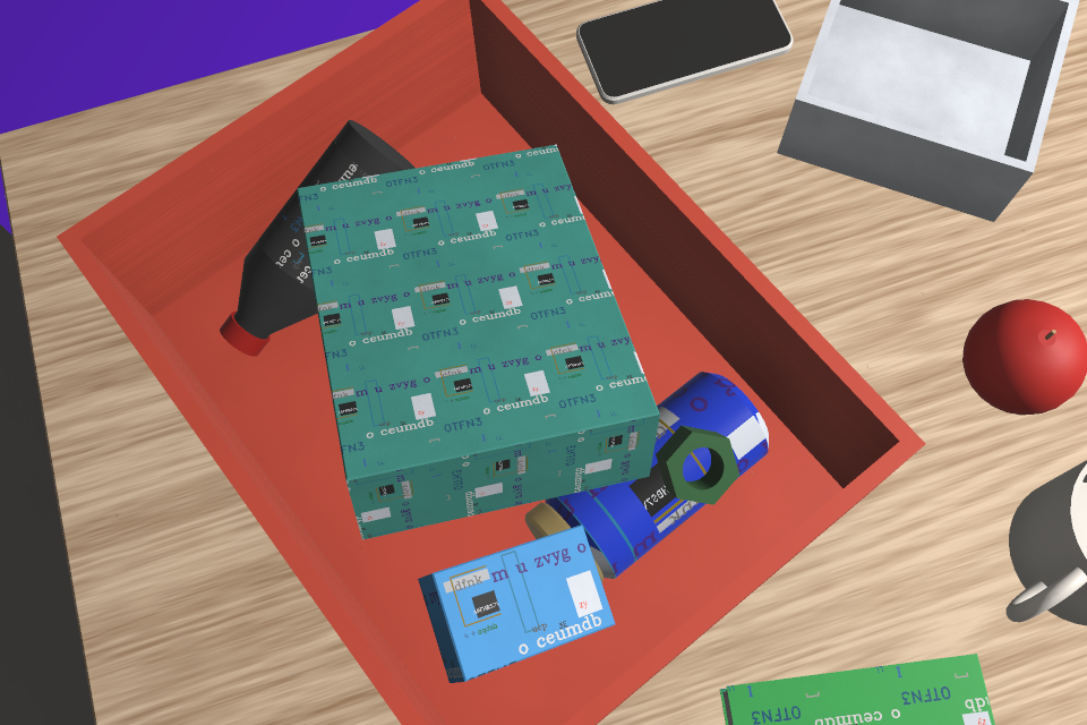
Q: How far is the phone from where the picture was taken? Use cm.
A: Its depth is about 79.1 centimetres.
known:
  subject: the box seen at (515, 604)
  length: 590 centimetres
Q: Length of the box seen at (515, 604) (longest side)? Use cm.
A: That 590 centimetres doesn't fit this picture. I'd estimate 9.3 centimetres.
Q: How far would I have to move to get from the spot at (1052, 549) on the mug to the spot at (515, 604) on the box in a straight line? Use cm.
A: Approximately 30.8 centimetres.
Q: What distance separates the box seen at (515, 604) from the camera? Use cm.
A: I'd estimate 56.1 centimetres.
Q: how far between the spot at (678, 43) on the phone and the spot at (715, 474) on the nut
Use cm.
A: That's roughly 34.7 centimetres.
